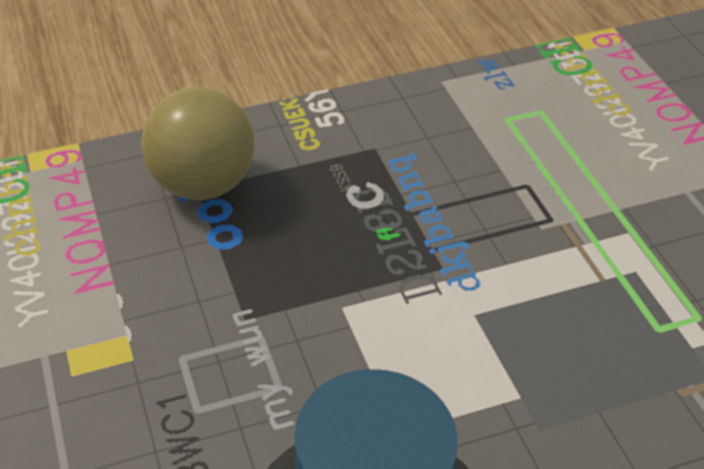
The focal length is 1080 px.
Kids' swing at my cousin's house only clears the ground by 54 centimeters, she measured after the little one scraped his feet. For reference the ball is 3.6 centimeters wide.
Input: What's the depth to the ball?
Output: About 33.8 centimeters
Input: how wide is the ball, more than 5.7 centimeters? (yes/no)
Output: No
